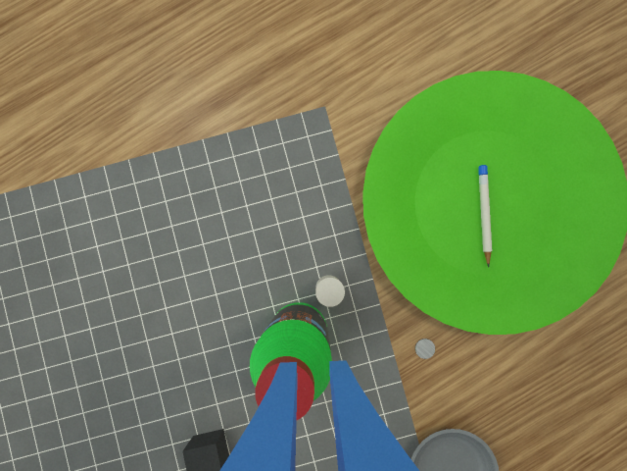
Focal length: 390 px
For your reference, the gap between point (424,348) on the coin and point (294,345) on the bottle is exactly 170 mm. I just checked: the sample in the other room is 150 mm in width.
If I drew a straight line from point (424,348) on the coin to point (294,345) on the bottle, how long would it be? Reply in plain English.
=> Straight-line distance, point (424,348) on the coin to point (294,345) on the bottle: 170 mm.
